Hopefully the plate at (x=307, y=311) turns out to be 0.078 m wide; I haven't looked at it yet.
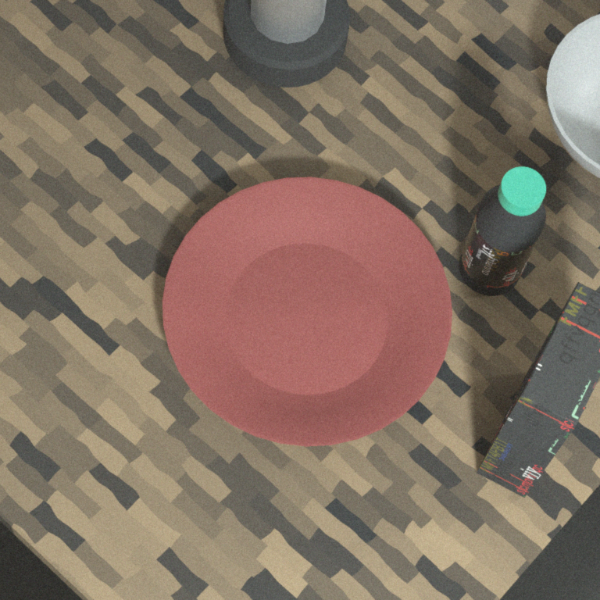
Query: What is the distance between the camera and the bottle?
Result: 1.073 m
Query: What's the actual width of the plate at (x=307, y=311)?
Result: 0.203 m
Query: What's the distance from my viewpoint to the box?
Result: 0.961 m
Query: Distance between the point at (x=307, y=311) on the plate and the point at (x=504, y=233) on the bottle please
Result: 0.161 m
